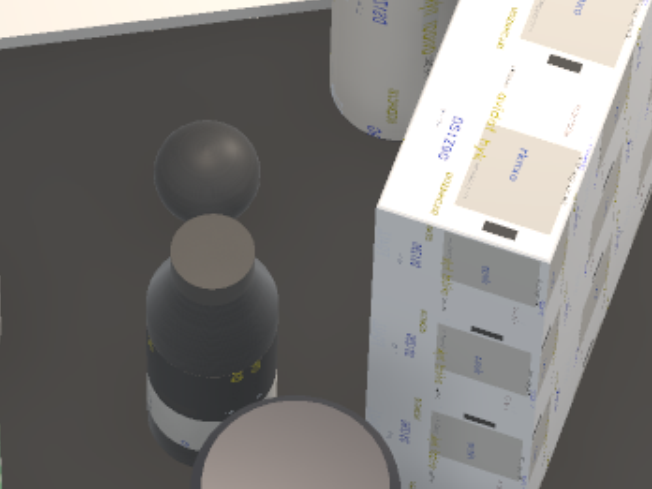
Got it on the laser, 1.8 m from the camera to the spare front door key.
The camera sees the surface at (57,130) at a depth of 2.62 m.
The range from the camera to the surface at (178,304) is 2.46 m.
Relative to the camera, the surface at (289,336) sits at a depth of 2.58 m.
